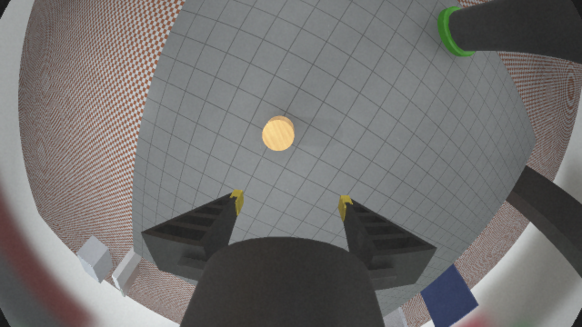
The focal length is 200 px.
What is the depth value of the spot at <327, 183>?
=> It's about 0.325 metres away.
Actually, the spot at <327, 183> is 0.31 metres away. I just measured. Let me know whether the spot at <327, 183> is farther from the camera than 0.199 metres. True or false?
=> true
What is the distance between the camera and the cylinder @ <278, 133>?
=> It's 0.249 metres away.
